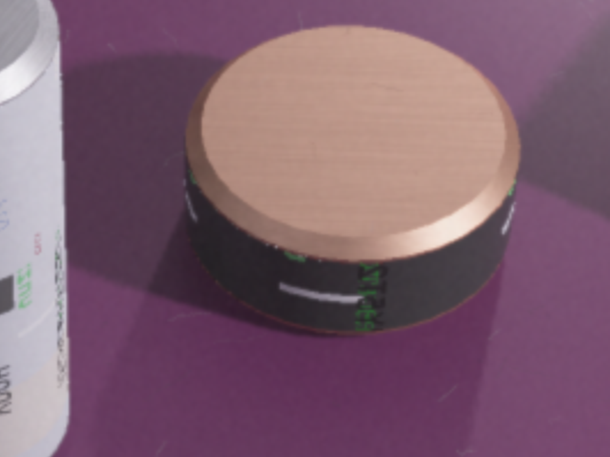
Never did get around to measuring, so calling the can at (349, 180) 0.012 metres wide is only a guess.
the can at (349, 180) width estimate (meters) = 0.082
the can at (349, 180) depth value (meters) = 0.784
